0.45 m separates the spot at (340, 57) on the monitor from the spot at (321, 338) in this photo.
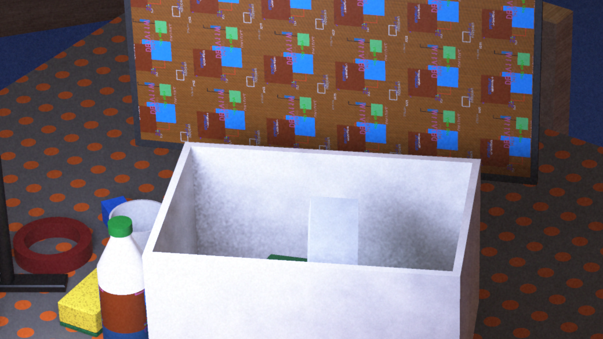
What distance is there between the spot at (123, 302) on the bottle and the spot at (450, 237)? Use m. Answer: 0.48 m
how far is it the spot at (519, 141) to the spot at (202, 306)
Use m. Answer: 0.55 m
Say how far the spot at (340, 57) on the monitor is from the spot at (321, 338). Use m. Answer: 0.45 m
